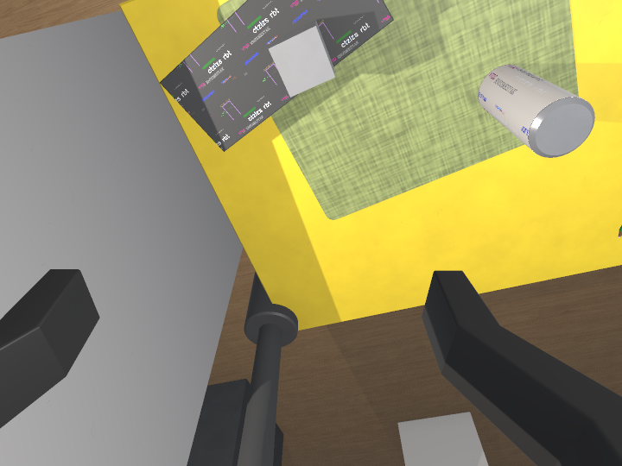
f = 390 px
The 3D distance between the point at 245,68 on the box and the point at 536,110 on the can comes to 27 centimeters.
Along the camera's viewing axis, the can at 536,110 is 33 centimeters out.
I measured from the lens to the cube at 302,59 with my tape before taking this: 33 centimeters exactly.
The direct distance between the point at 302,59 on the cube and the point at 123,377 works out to 42 centimeters.
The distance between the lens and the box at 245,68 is 38 centimeters.
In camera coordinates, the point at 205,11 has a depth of 40 centimeters.
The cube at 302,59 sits 33 centimeters from the camera.
